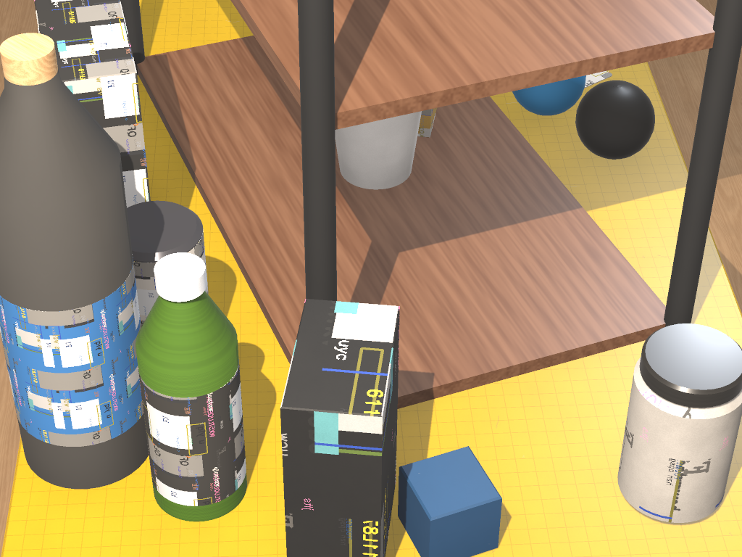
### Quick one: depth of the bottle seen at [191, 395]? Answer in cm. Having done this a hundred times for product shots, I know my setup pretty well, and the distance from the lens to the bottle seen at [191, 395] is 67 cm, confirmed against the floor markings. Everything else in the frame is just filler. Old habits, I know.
67

